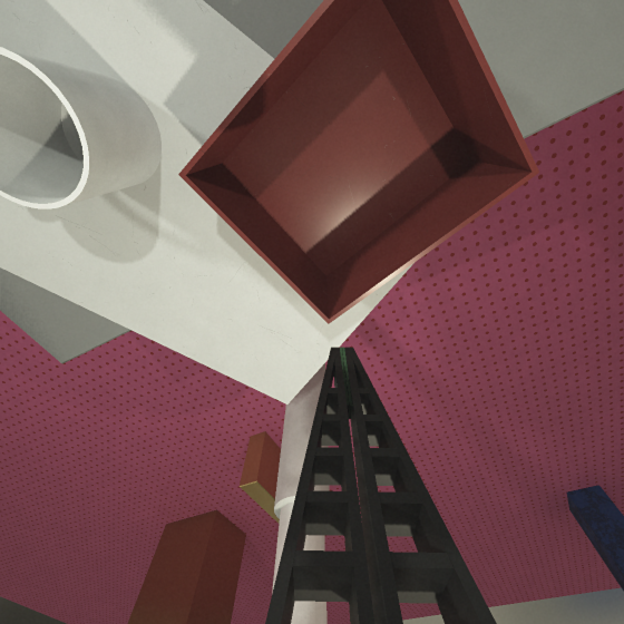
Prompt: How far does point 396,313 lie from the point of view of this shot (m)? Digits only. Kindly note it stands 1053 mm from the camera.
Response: 1.053

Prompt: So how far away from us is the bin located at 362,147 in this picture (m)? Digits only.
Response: 0.188

